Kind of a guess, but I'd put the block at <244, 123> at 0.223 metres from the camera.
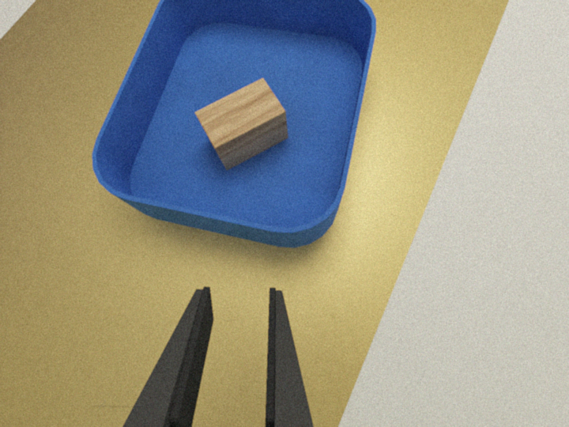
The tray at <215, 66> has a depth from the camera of 0.275 metres.
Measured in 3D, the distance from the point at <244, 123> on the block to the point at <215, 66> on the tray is 0.095 metres.
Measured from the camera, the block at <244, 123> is 0.215 metres away.
